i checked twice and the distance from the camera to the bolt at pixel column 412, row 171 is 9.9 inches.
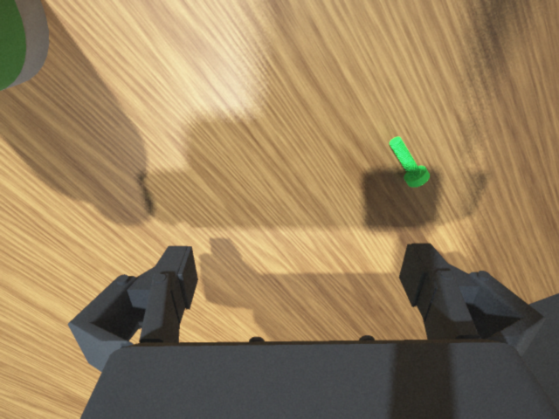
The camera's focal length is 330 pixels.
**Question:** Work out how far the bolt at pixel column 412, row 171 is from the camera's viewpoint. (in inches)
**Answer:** 9.9

